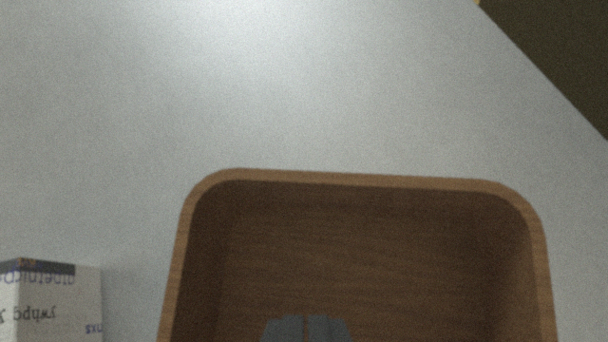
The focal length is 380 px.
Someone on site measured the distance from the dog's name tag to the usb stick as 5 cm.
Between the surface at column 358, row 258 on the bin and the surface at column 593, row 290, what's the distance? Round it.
Straight line: 10 cm.

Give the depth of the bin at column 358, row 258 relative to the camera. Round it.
18 cm.

